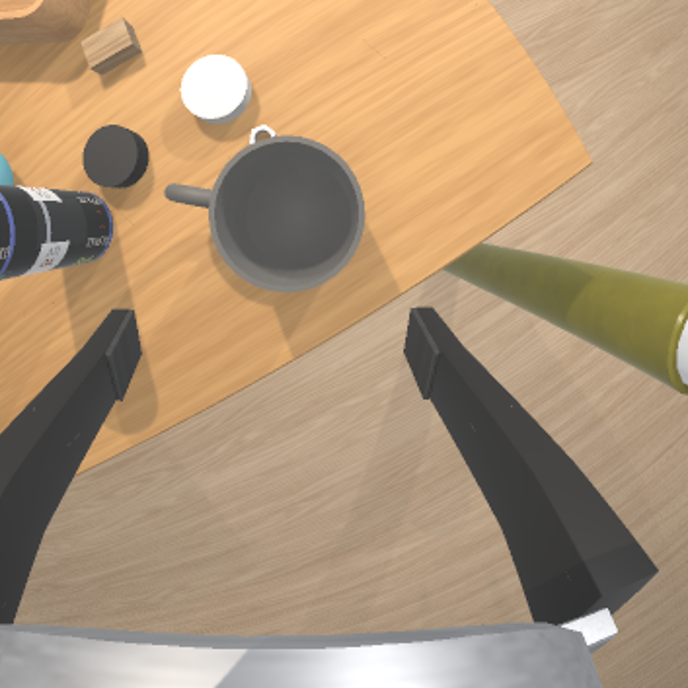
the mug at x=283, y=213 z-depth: 0.28 m
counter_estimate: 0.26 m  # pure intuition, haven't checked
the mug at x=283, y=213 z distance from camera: 0.28 m
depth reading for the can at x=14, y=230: 0.17 m
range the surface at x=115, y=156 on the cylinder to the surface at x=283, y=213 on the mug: 0.12 m
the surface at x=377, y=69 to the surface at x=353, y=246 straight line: 0.145 m
